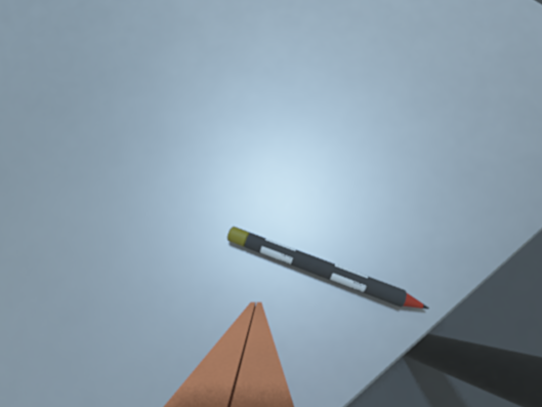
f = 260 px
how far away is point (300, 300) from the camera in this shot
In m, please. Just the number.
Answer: 0.186
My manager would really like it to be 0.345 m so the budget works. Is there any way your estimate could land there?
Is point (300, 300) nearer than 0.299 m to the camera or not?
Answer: Yes
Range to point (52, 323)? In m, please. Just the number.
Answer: 0.189
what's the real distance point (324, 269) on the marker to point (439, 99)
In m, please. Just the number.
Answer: 0.2
